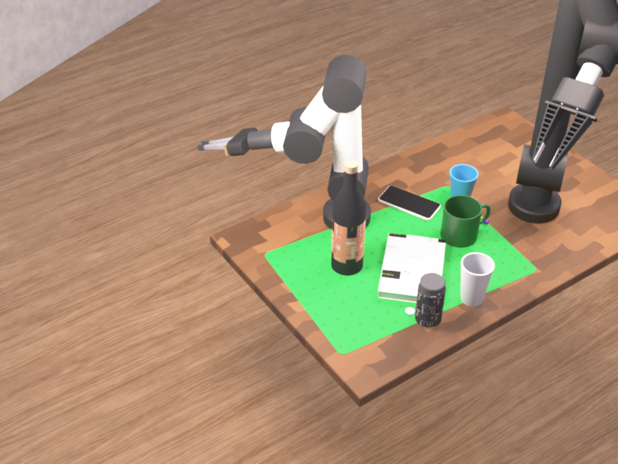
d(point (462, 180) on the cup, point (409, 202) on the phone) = 16 centimetres
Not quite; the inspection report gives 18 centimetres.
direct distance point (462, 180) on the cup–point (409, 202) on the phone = 18 centimetres
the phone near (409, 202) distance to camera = 273 centimetres
